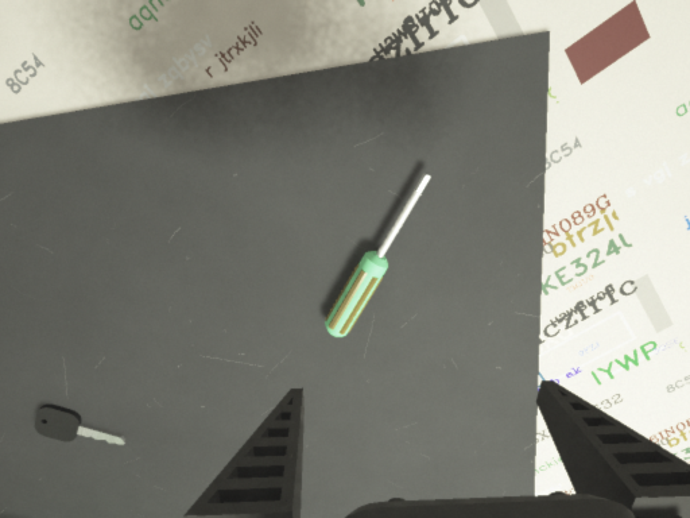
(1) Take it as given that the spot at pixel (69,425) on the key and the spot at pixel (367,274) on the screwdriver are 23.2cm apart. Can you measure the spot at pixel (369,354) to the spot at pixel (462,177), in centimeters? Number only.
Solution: 12.4
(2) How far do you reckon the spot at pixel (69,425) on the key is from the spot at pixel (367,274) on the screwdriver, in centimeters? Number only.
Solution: 23.2
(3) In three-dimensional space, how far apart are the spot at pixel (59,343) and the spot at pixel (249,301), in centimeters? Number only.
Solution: 12.4
